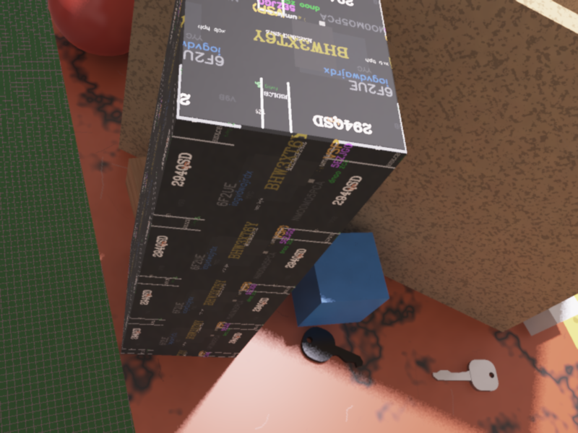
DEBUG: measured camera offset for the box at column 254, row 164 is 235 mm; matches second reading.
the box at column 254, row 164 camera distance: 235 mm
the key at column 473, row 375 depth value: 541 mm
